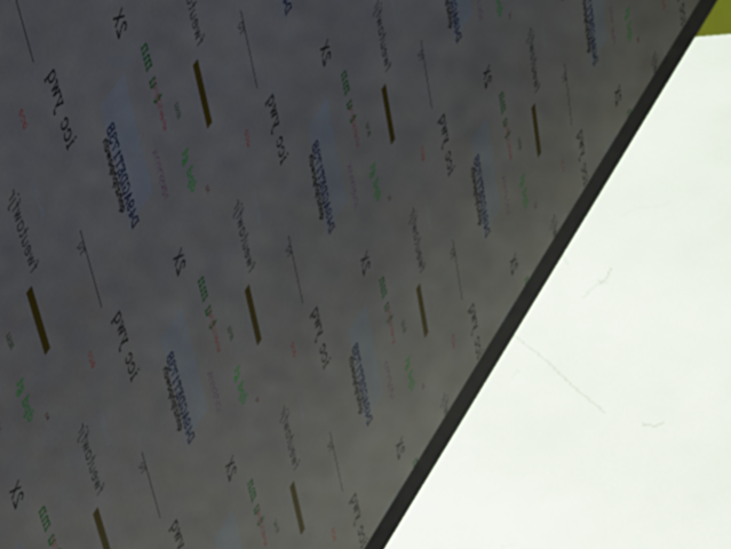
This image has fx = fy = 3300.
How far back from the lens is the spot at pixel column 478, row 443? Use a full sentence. The range from the camera to the spot at pixel column 478, row 443 is 102.8 cm.
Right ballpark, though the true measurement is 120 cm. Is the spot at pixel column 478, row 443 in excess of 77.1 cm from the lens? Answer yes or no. Yes.
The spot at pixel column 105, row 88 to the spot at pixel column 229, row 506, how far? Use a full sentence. The vector from the spot at pixel column 105, row 88 to the spot at pixel column 229, row 506 has a length of 15.3 cm.
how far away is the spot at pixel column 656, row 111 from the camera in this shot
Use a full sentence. The spot at pixel column 656, row 111 has a depth from the camera of 130.7 cm.
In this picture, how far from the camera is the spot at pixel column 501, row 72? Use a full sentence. The z-distance from the camera to the spot at pixel column 501, row 72 is 93.5 cm.
